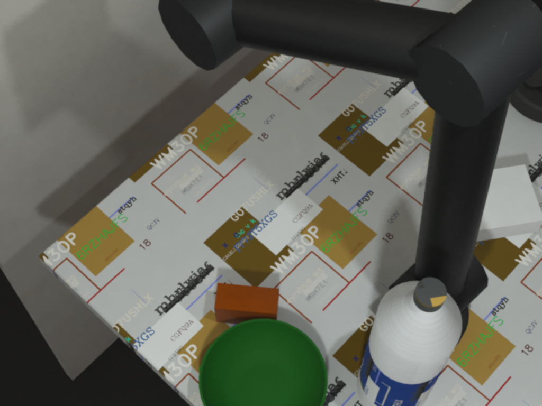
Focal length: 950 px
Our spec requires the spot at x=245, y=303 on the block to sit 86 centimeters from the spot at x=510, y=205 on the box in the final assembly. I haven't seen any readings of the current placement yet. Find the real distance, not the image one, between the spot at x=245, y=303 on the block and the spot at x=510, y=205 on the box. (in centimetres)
Approximately 37.7 centimeters
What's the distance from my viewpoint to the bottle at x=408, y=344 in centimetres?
Approximately 94.5 centimeters
